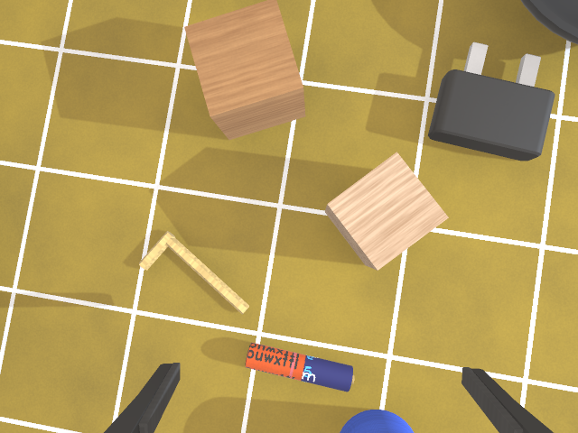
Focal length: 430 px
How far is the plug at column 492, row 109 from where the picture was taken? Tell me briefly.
Around 17.3 cm.

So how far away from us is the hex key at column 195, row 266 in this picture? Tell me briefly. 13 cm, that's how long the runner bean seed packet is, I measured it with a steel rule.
The hex key at column 195, row 266 sits about 18.7 cm away.

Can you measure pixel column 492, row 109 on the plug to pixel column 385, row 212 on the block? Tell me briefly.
The distance is about 6.8 cm.

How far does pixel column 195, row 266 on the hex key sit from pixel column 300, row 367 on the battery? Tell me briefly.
Just about 6.1 cm.

